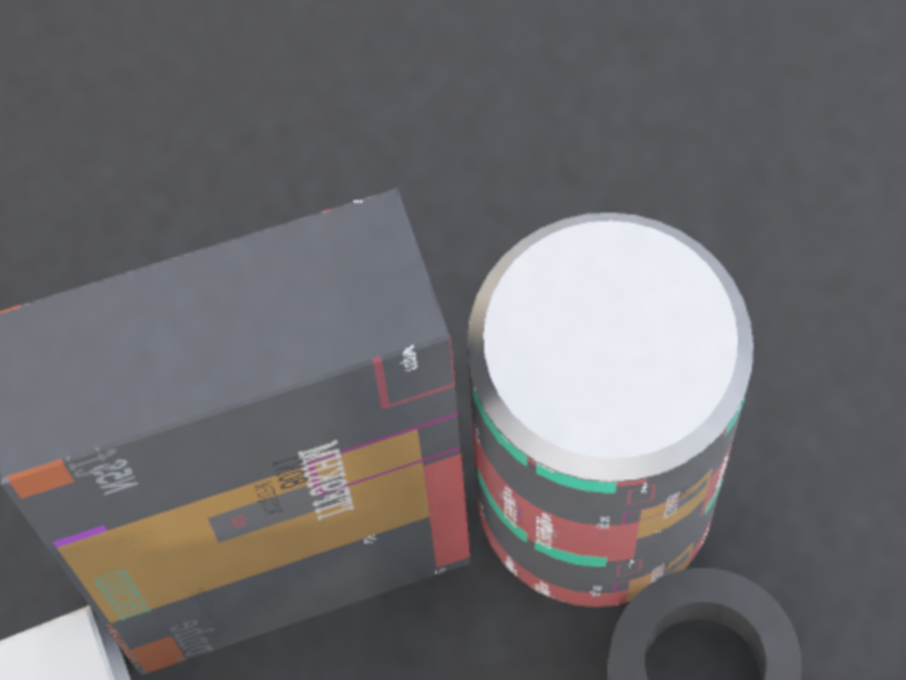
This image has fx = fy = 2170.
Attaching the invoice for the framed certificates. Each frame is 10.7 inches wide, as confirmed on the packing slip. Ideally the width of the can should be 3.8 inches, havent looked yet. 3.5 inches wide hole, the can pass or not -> yep
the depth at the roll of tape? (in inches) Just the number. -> 22.7
